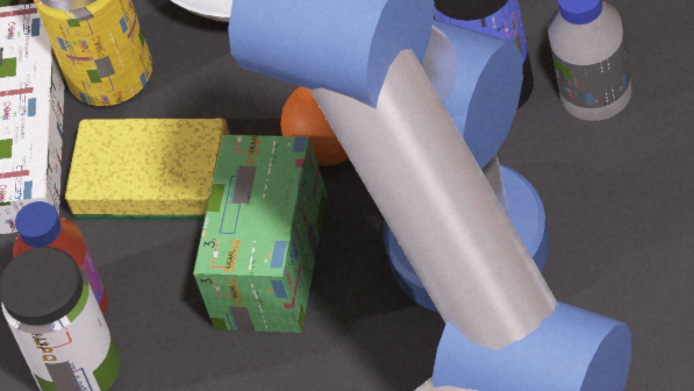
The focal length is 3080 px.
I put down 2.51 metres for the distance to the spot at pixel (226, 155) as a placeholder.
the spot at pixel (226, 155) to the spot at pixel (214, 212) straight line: 0.05 metres.
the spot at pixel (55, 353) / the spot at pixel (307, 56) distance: 0.38 metres.
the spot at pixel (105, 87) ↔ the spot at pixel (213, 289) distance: 0.23 metres.
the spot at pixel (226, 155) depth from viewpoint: 2.18 metres.
